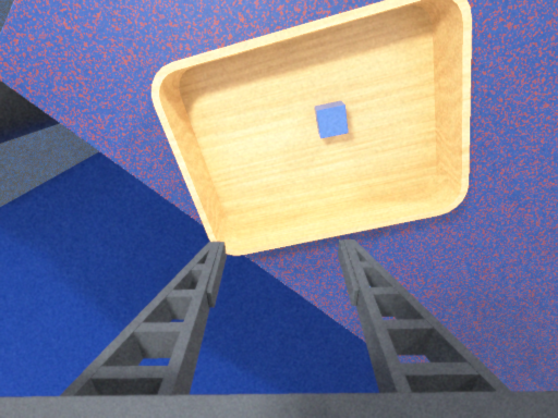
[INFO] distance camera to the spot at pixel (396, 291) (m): 0.08
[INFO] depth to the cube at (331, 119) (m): 0.294
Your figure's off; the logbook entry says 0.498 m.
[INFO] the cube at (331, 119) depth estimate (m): 0.498
